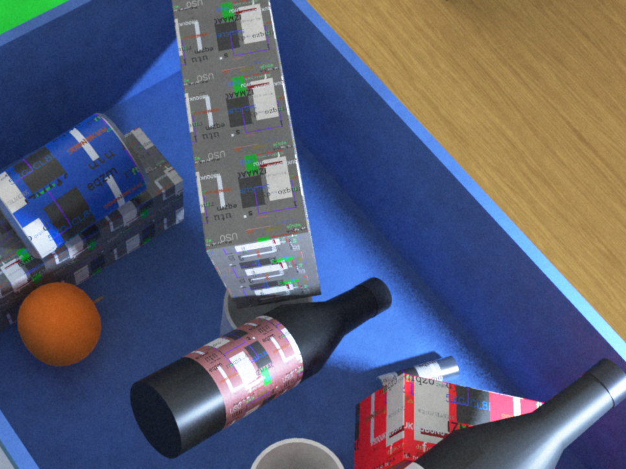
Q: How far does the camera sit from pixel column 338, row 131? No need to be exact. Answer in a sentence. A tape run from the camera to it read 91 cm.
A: The camera sees pixel column 338, row 131 at a depth of 91 cm.
